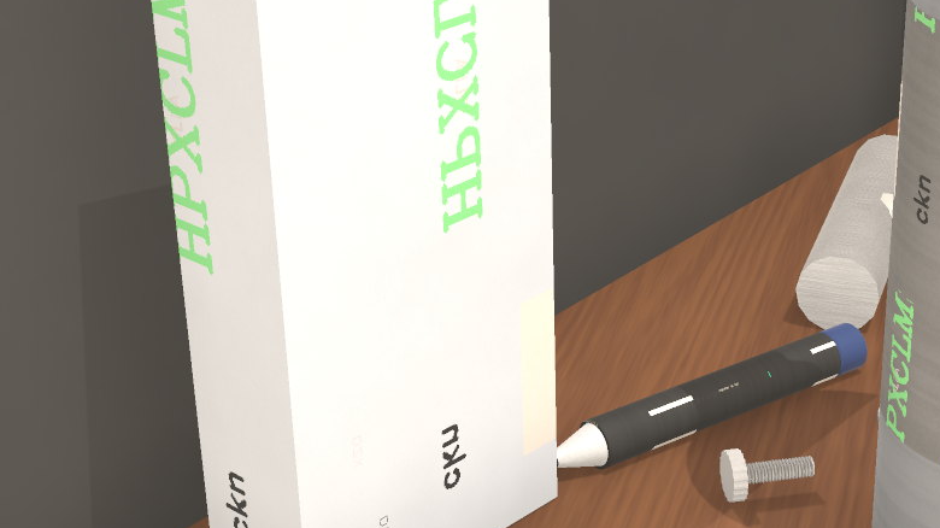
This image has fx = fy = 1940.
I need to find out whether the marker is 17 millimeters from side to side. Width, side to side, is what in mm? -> About 14 millimeters.
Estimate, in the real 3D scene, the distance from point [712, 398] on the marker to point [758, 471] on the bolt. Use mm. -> About 37 millimeters.
